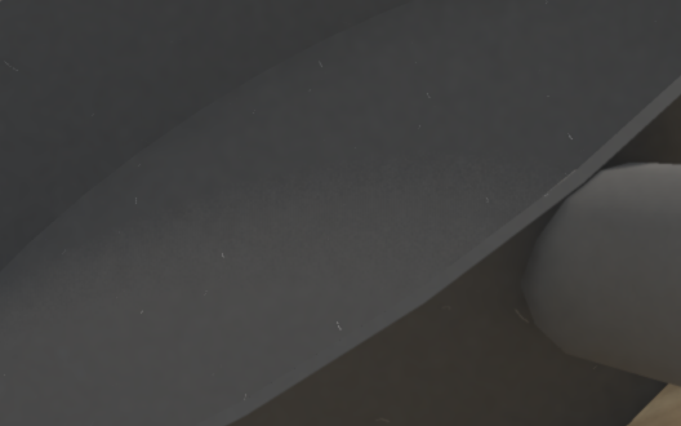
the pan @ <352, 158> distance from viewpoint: 308 mm.
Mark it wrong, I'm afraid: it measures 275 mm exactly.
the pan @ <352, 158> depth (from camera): 275 mm.
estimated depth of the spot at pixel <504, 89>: 266 mm.
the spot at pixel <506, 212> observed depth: 232 mm.
